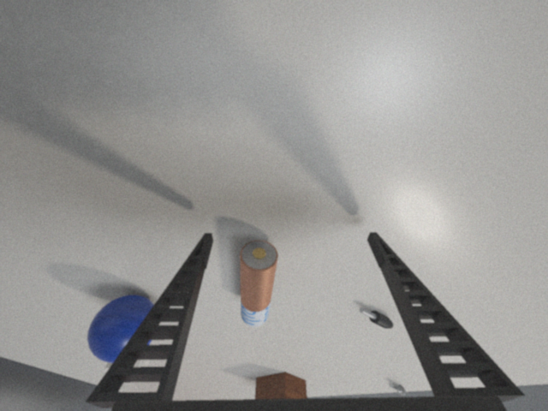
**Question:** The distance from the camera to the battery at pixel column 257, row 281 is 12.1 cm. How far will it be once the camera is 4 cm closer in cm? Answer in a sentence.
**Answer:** It works out to 8.1 cm.

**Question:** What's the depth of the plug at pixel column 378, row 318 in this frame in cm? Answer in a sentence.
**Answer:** Relative to the camera, the plug at pixel column 378, row 318 sits at a depth of 17.8 cm.

